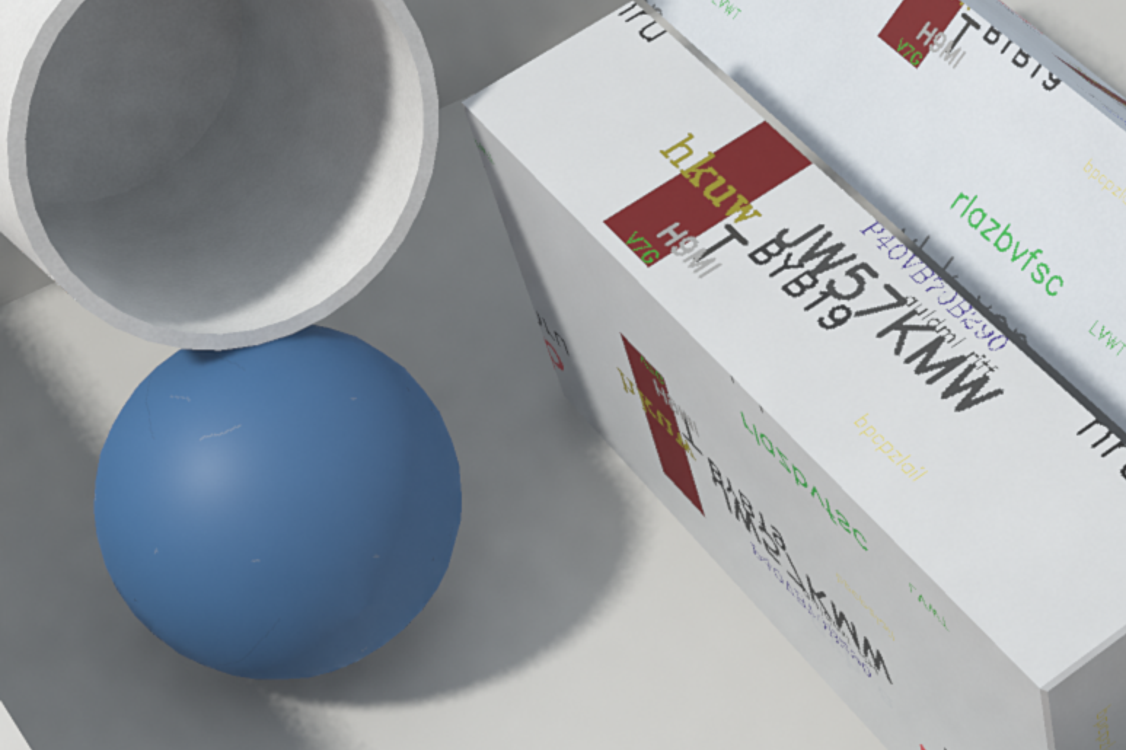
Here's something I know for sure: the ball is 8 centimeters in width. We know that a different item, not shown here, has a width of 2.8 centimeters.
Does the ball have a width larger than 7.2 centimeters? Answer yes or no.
yes
